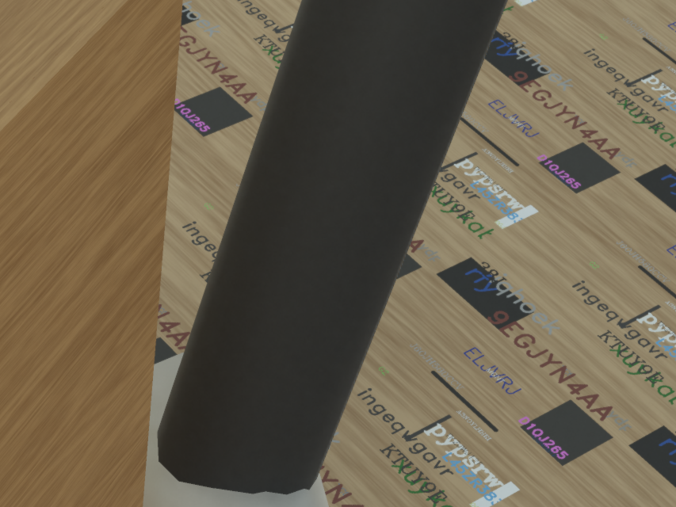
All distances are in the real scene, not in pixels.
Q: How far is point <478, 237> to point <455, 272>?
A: The 3D distance between point <478, 237> and point <455, 272> comes to 1.4 in.
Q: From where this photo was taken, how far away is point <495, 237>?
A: The distance from the camera to point <495, 237> is 54.3 in.
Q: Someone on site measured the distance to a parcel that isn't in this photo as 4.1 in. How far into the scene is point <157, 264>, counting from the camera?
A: The distance from the camera to point <157, 264> is 29.8 in.
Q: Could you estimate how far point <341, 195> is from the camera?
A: The range from the camera to point <341, 195> is 33.9 in.
